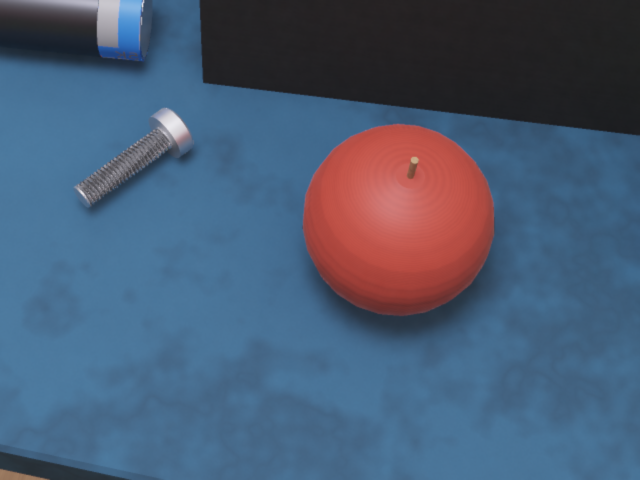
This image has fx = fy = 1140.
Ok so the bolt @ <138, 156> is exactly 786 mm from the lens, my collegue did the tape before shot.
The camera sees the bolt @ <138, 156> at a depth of 786 mm.
